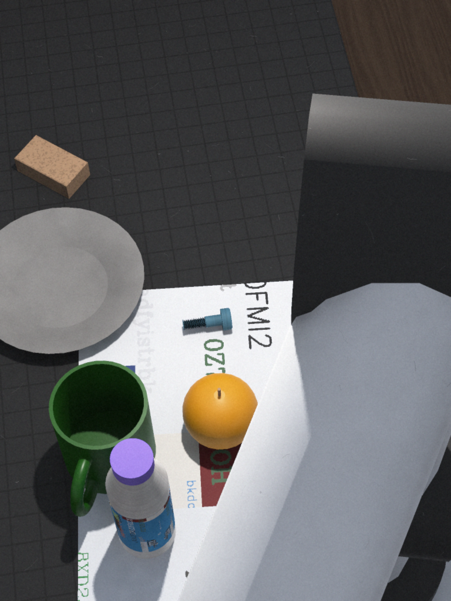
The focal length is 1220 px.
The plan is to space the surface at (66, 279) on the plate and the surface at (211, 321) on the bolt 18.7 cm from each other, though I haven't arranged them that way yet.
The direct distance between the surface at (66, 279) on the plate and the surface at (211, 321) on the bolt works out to 14 cm.
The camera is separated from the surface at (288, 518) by 47.7 cm.
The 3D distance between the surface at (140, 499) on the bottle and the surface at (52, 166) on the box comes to 38.9 cm.
